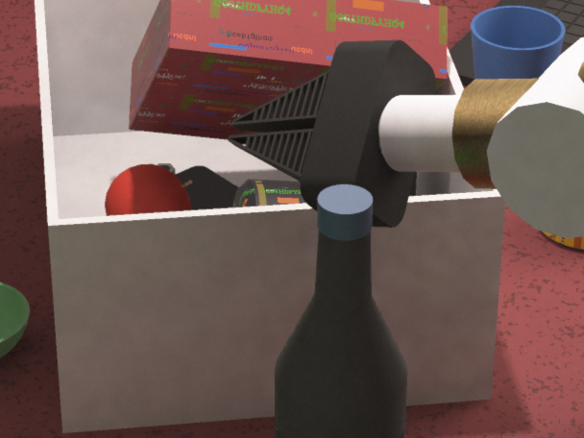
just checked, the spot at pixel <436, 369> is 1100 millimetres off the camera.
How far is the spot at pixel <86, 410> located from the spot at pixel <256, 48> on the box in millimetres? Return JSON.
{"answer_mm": 209}

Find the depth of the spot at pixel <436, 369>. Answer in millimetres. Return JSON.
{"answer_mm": 1100}

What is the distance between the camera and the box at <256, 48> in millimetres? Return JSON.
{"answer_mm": 1113}

